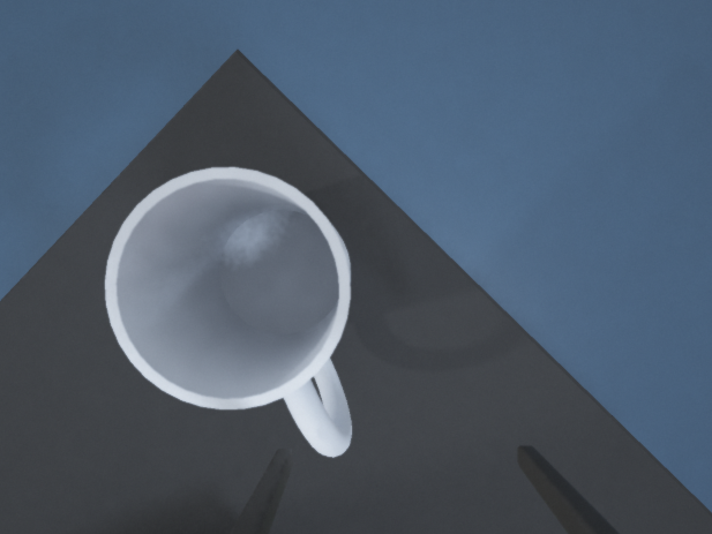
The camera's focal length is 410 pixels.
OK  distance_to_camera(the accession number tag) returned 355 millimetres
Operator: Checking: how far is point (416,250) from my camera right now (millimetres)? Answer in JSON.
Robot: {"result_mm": 202}
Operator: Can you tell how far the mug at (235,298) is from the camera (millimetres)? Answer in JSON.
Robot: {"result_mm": 198}
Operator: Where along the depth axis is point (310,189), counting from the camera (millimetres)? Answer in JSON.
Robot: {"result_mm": 200}
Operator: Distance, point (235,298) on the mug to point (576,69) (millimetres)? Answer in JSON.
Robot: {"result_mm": 1126}
